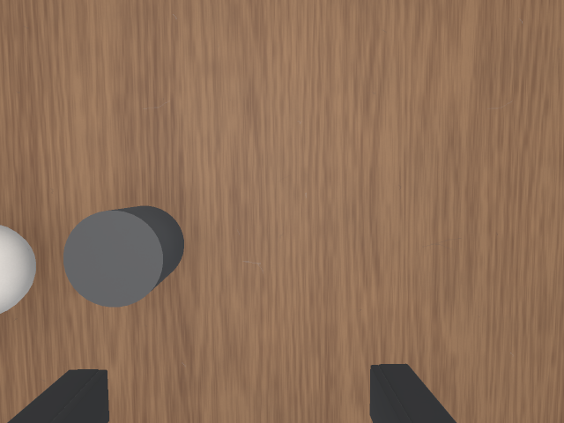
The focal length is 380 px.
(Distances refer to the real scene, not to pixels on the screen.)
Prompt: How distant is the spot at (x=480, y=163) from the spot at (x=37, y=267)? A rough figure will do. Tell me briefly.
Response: ~28 cm

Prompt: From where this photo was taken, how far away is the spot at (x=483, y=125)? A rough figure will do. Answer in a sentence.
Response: It's 24 cm away.

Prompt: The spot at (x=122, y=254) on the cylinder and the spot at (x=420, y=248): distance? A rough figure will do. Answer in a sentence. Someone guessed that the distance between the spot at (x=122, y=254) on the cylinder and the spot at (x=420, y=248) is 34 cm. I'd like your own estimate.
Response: They're about 18 cm apart.

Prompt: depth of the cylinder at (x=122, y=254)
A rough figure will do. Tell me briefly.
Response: Depth: 18 cm.

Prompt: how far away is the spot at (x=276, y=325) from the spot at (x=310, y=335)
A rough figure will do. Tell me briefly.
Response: ~2 cm

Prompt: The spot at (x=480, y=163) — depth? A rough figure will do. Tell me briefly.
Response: 24 cm, roughly.

